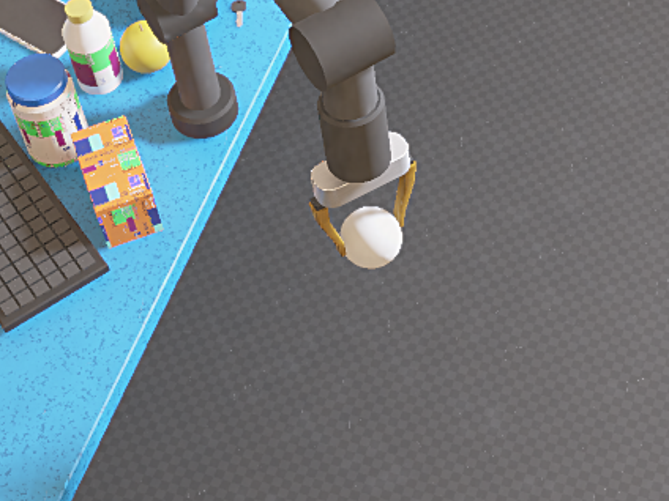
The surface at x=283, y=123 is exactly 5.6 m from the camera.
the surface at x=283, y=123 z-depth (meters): 5.6
